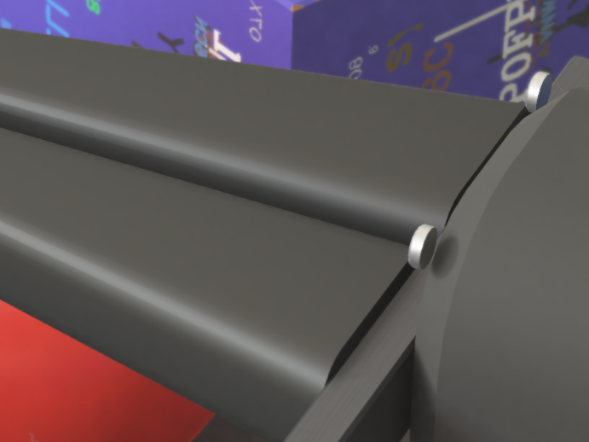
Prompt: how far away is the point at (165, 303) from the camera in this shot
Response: Approx. 40 centimeters

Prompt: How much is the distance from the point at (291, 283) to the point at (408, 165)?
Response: Approx. 3 centimeters

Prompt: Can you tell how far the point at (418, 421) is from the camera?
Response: Approx. 40 centimeters

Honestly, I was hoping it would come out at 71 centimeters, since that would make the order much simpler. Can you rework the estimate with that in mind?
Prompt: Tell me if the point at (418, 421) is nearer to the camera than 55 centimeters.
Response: Yes

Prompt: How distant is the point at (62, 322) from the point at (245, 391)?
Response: Approx. 3 centimeters

